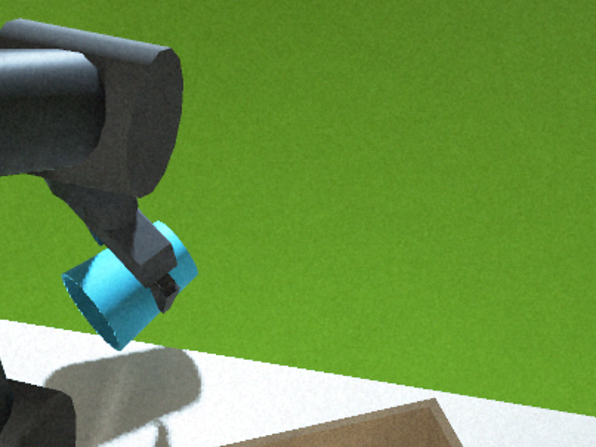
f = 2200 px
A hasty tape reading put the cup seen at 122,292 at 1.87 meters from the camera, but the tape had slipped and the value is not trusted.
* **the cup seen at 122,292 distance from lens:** 1.72 meters
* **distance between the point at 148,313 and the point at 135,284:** 0.03 meters
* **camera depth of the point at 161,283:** 1.67 meters
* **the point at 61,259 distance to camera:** 2.9 meters
